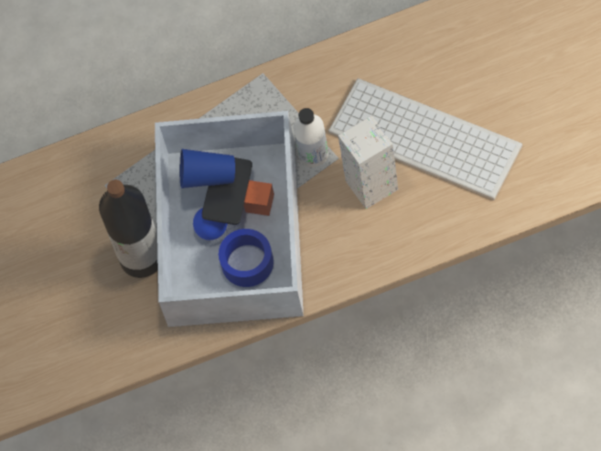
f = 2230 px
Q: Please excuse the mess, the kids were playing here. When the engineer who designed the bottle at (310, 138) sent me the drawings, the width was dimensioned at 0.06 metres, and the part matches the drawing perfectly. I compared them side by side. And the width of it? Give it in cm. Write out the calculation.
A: Physical size ~ 6.0 cm (as stated)
Answer: 6.0 cm
